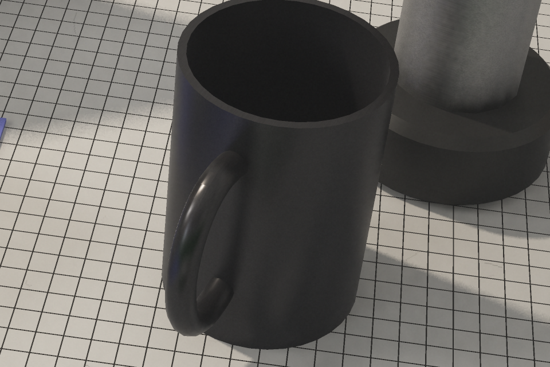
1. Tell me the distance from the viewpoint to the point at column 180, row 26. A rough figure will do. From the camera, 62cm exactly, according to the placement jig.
62cm, as you mentioned.
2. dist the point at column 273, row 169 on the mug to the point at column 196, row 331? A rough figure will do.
Straight line: 6cm.
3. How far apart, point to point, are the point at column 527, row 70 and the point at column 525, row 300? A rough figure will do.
It comes to 10cm.
